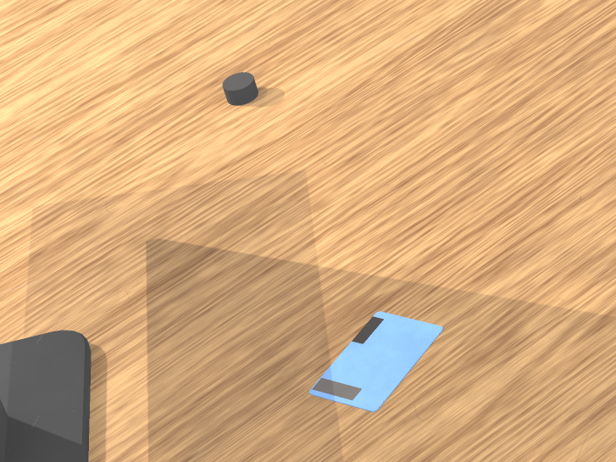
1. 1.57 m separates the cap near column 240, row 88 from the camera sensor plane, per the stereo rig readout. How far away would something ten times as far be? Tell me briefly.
Going by the figure you gave, it's 15.7 m.
